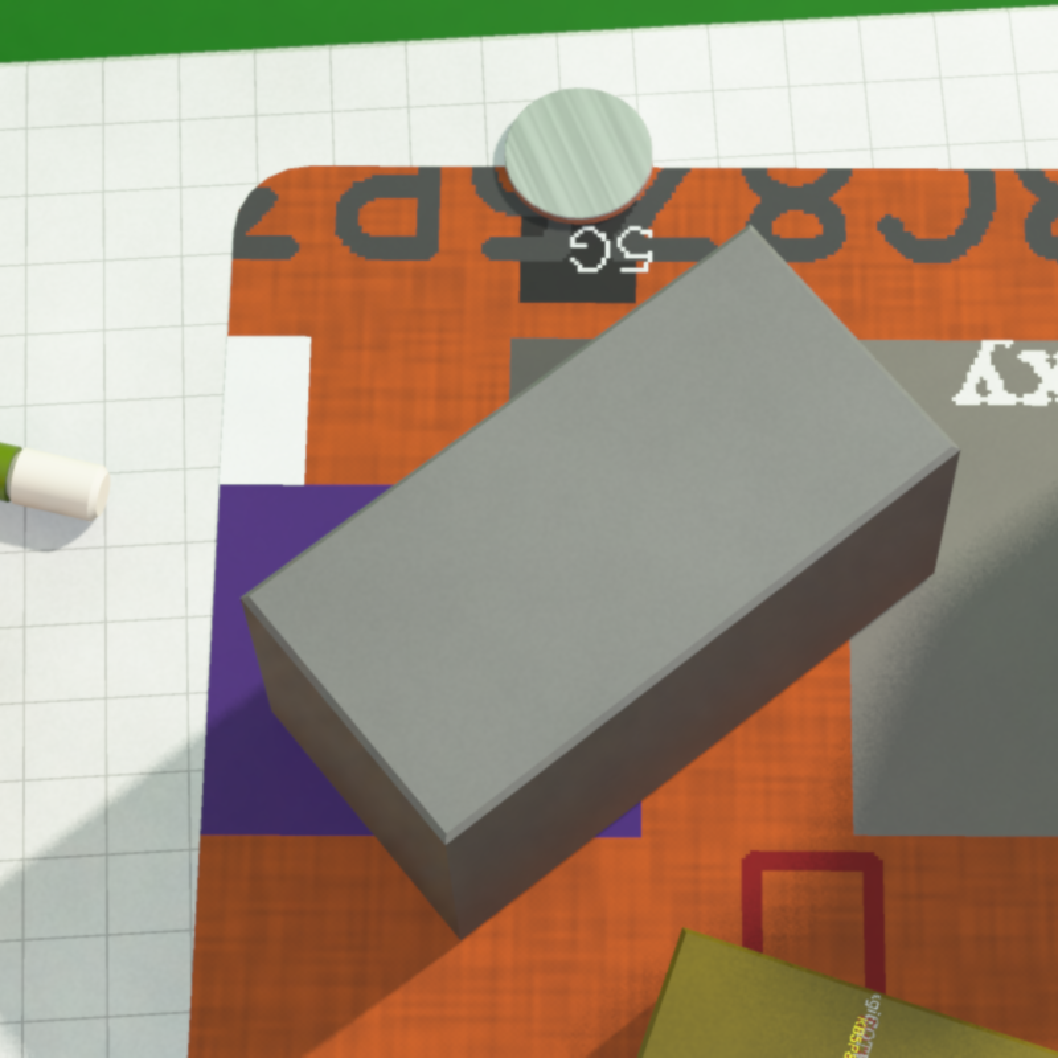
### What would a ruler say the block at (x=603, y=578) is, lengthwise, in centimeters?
9.5 centimeters, roughly.

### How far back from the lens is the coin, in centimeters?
54.1 centimeters, roughly.

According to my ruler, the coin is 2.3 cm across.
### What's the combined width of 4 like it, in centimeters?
It works out to 9.2 centimeters.

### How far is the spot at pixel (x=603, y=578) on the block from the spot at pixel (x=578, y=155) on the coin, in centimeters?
Straight line: 9.9 centimeters.

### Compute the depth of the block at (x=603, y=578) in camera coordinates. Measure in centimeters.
Depth: 47.3 centimeters.

